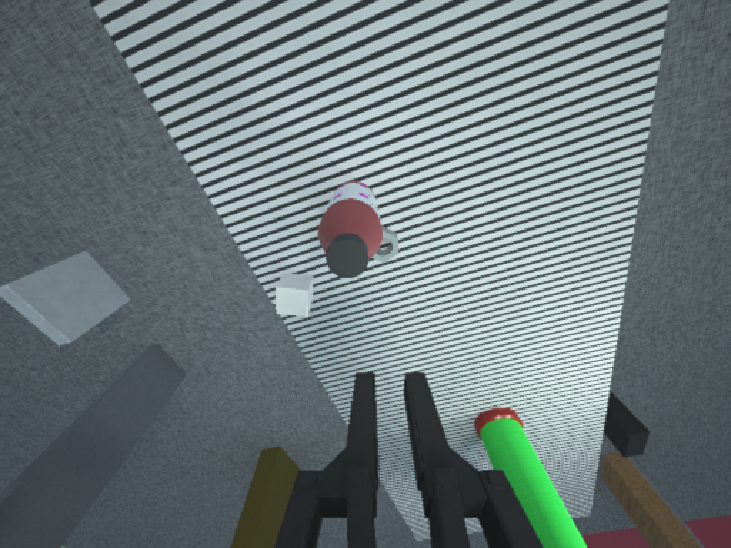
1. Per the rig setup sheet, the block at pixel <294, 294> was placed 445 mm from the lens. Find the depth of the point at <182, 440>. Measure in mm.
approx. 2676 mm
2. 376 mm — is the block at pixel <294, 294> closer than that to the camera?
no
